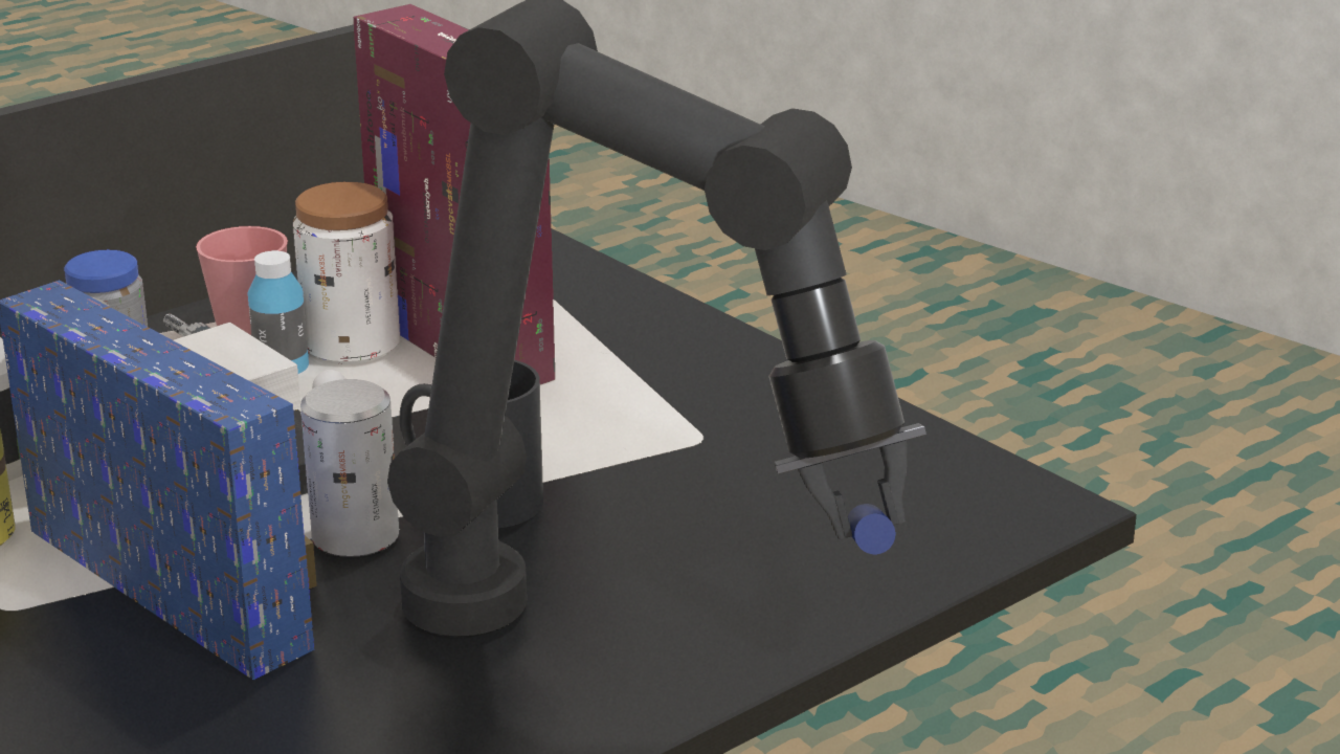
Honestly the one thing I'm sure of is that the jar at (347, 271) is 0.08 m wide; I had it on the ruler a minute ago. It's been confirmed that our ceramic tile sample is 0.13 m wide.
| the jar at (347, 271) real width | 0.08 m |
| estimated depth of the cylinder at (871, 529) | 1.33 m |
